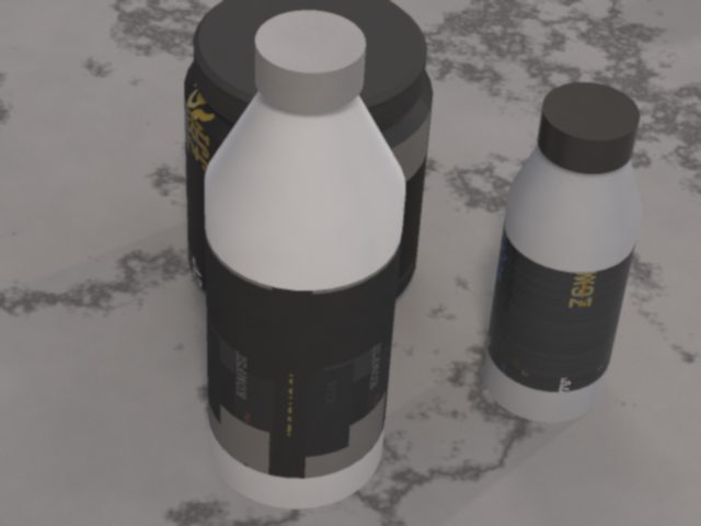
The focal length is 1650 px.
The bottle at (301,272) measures 5.7 cm across.
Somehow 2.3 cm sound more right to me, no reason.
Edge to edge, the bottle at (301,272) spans 5.7 cm.
